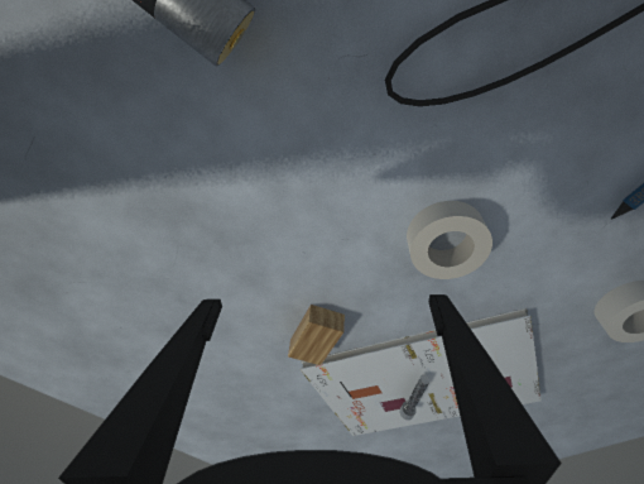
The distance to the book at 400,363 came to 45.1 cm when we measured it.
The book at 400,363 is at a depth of 45.1 cm.
